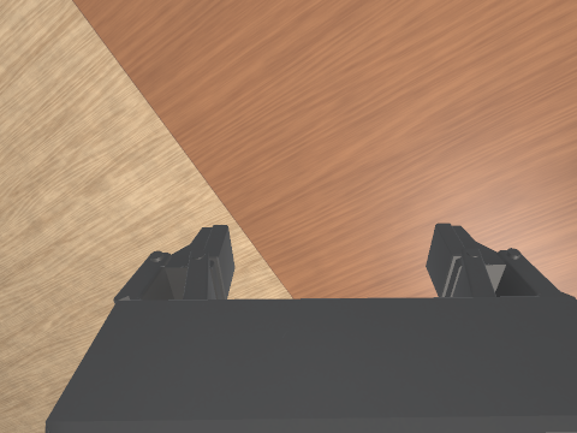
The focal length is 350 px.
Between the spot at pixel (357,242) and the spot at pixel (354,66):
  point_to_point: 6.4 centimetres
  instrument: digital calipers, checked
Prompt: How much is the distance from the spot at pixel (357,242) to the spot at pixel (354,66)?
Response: No need to estimate: it's 6.4 centimetres.

